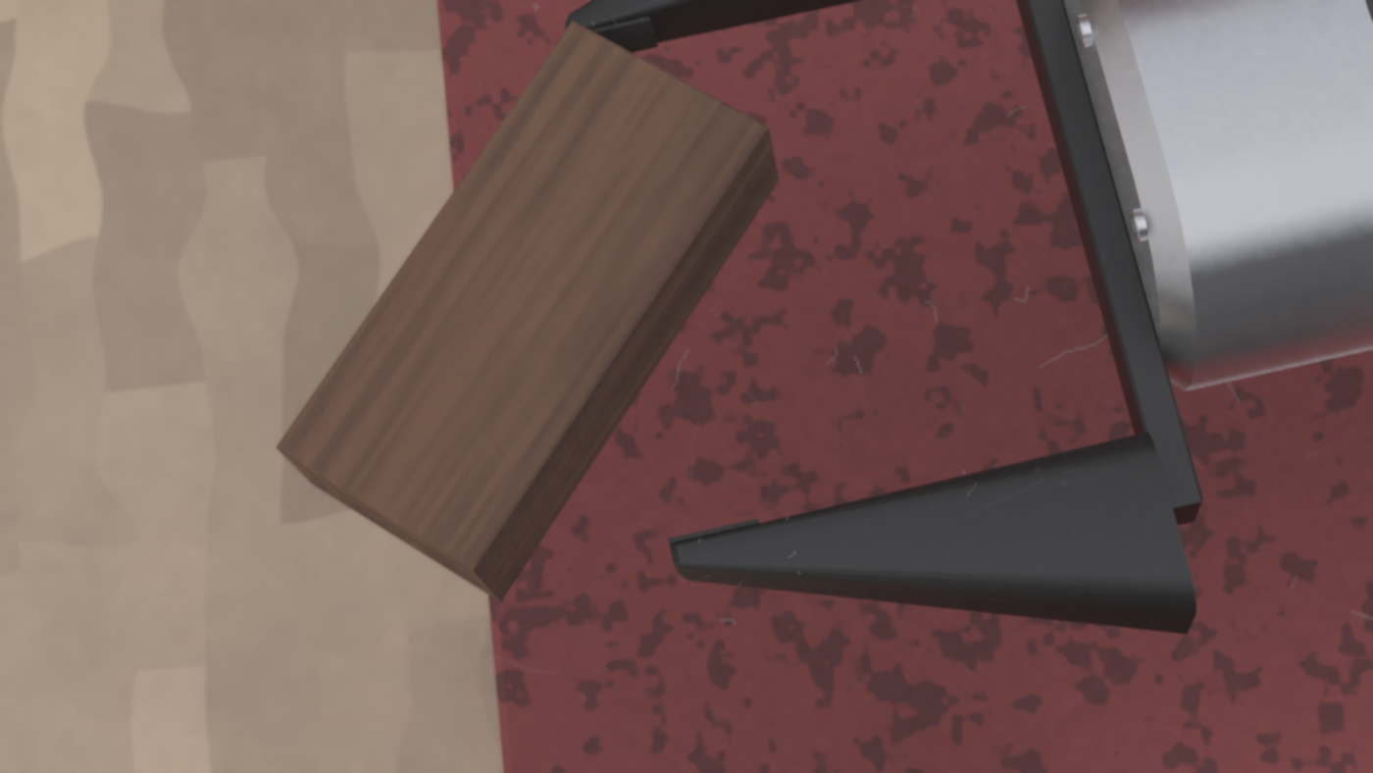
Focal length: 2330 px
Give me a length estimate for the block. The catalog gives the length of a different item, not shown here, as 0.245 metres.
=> Approx. 0.088 metres
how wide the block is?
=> Approx. 0.044 metres
